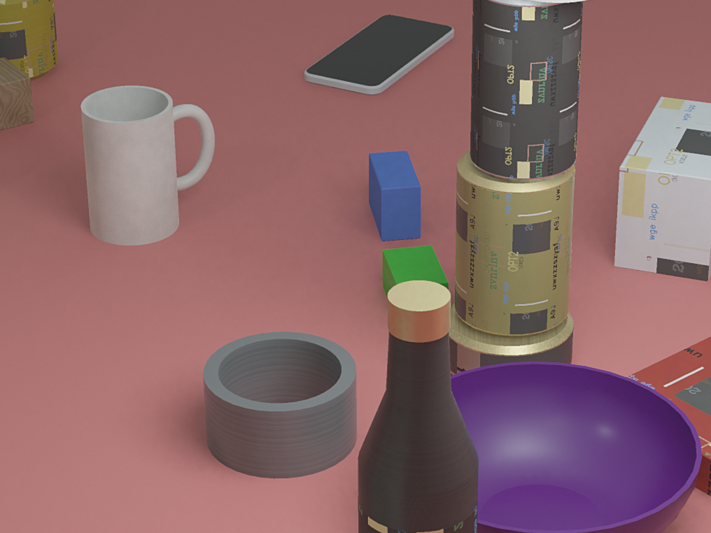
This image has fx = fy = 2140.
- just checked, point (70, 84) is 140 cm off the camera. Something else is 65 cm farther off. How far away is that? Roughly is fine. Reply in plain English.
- That comes to 205 cm.
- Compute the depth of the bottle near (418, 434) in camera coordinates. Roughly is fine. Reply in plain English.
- The range from the camera to the bottle near (418, 434) is 80 cm.
